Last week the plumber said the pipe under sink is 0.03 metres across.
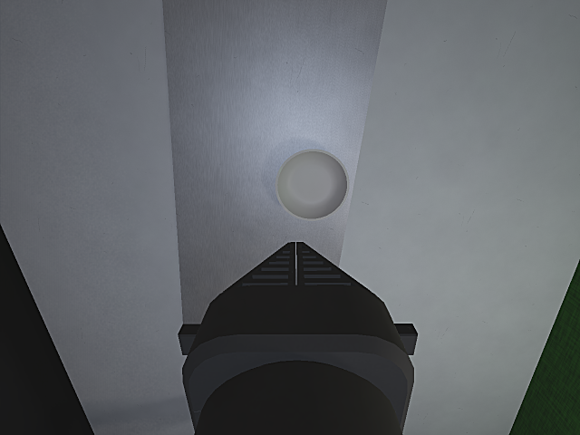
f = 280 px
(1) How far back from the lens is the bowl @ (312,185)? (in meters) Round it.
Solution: 0.37
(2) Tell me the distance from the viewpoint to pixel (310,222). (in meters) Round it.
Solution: 0.39
